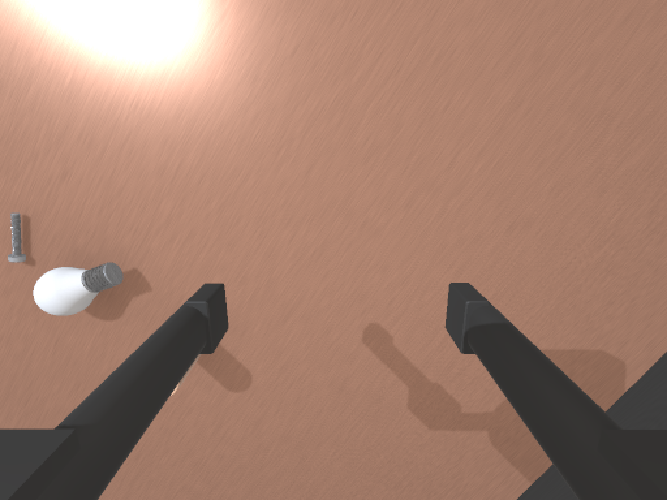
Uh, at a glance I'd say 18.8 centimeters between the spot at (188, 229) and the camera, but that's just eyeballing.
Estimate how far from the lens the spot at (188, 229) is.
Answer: 23.6 centimeters
